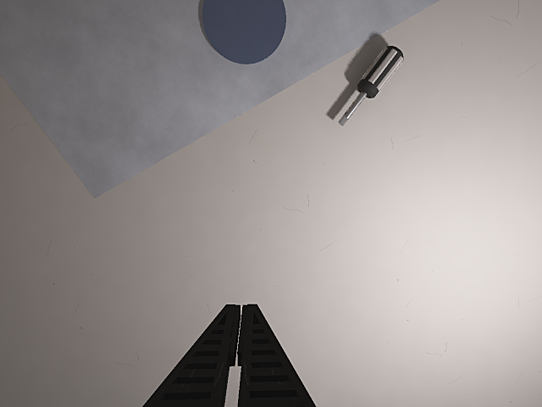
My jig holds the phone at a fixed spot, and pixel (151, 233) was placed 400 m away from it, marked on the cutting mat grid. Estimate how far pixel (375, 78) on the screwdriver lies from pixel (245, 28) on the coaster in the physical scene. 157 millimetres
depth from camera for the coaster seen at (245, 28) Close to 340 millimetres.
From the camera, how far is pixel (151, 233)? It looks closer to 400 millimetres, so I'd double-check that 400 m.
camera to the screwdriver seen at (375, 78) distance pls Somewhere near 342 millimetres.
